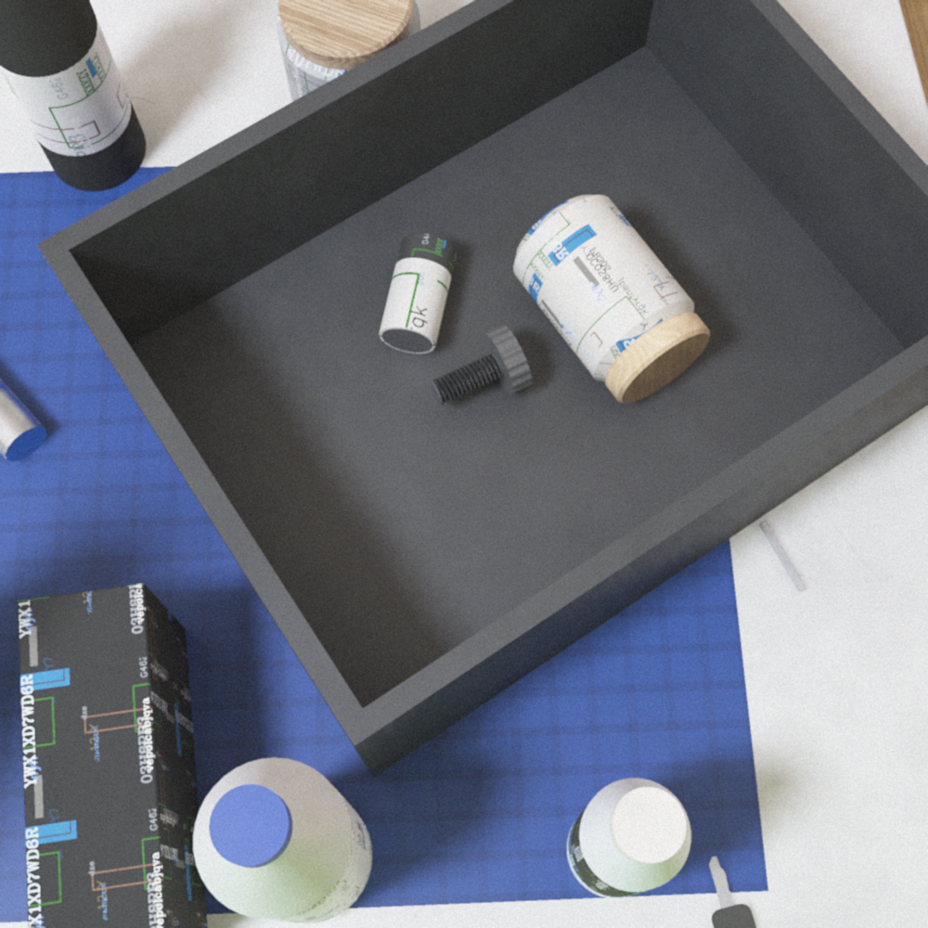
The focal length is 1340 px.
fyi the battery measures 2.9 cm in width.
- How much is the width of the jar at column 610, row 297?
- about 6 cm
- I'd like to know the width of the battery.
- 2.9 cm
